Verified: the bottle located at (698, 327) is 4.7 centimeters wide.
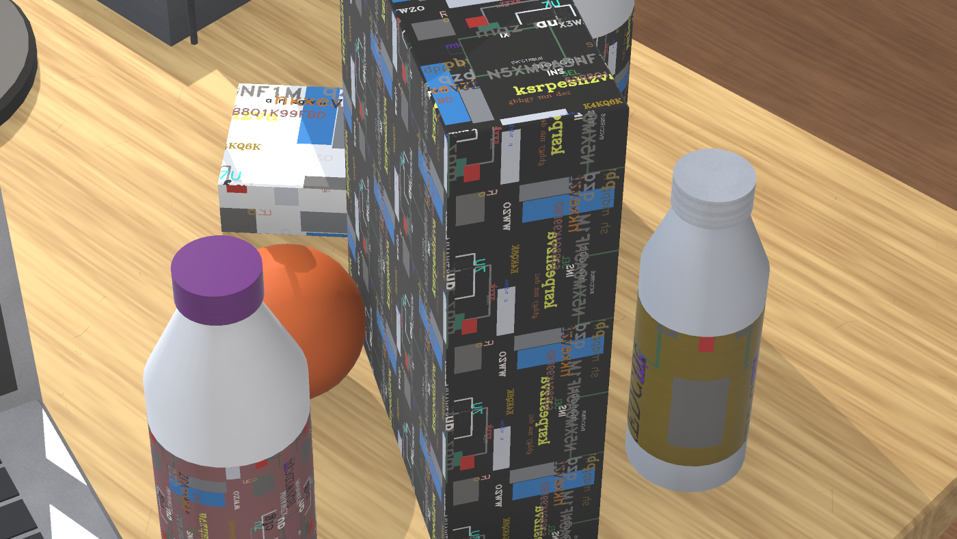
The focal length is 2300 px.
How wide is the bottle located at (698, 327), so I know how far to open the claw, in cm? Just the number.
4.7

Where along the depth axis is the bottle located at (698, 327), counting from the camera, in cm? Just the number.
84.3

